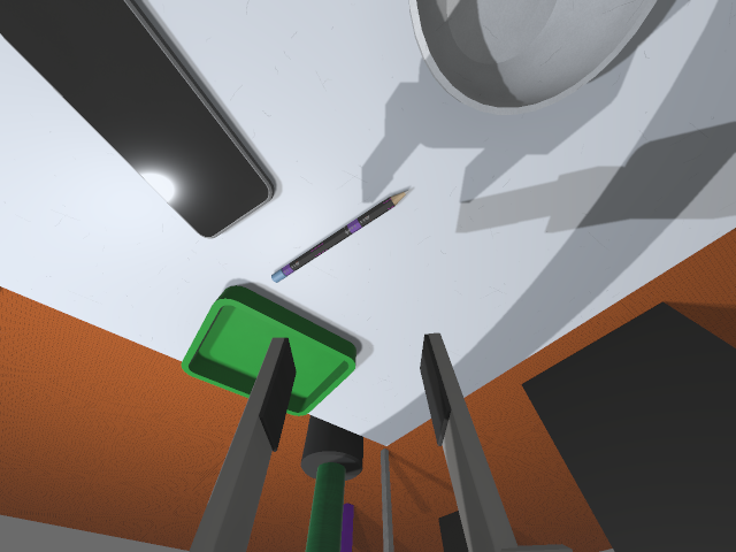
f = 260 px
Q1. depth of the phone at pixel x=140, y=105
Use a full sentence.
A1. The phone at pixel x=140, y=105 sits 0.159m from the camera.

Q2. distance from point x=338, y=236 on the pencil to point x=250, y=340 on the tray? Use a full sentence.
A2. The distance from point x=338, y=236 on the pencil to point x=250, y=340 on the tray is 0.153m.

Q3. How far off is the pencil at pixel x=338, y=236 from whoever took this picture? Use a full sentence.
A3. The camera sees the pencil at pixel x=338, y=236 at a depth of 0.204m.

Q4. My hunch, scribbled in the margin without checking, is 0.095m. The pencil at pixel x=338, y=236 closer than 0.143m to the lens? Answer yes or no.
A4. No.

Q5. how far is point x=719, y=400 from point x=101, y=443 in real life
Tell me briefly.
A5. Straight-line distance, point x=101, y=443 to point x=719, y=400: 3.124m.

